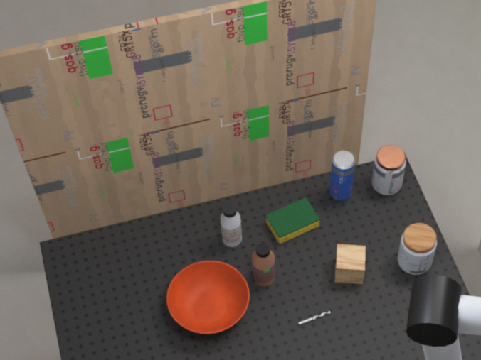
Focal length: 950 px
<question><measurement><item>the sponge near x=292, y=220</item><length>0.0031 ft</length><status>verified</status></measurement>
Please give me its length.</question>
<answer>About 0.4 ft, going by the photo. Is 0.0031 ft a typo?</answer>
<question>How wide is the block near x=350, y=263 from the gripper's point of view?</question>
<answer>~0.2 ft</answer>
